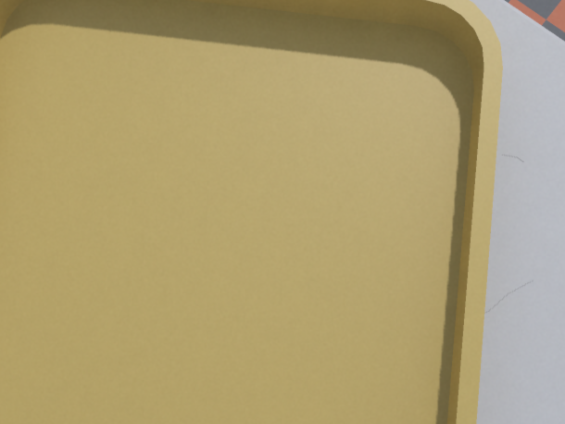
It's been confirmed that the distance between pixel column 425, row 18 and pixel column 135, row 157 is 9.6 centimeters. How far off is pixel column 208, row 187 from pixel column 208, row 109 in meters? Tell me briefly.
Straight line: 0.024 meters.
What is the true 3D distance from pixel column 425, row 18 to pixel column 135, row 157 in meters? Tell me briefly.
Straight line: 0.096 meters.
